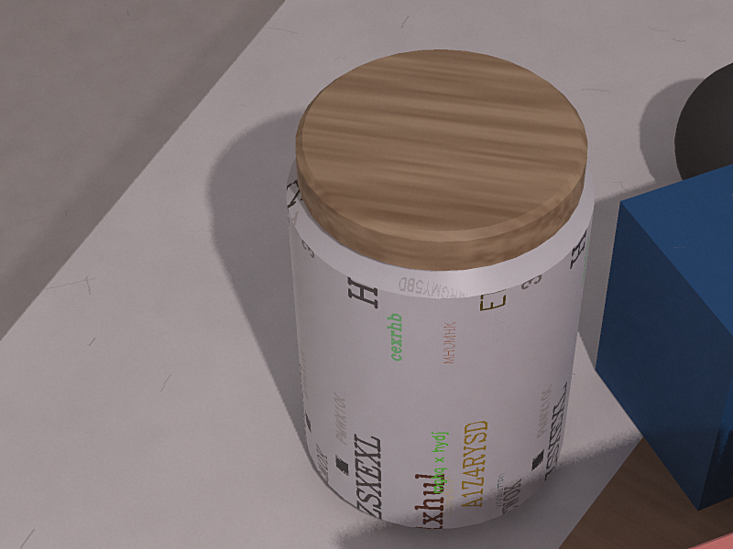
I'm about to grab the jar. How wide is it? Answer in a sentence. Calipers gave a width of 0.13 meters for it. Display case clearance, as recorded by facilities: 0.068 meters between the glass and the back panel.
Width-wise, the jar comes in at 0.13 meters.
